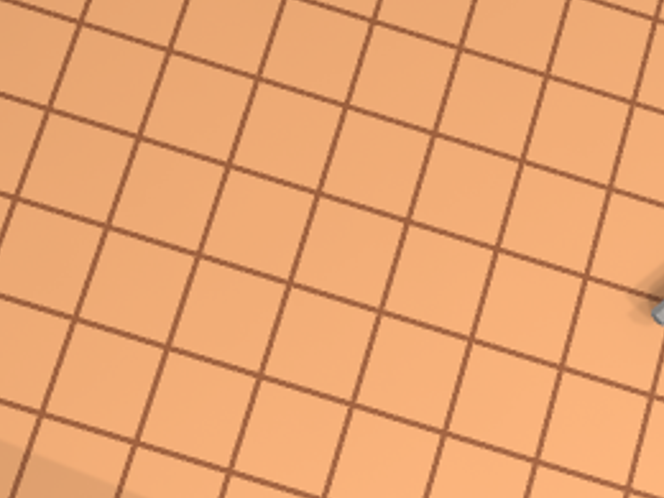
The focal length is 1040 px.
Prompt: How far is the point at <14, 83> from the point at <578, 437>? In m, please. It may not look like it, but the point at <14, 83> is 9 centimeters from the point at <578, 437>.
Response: 0.09

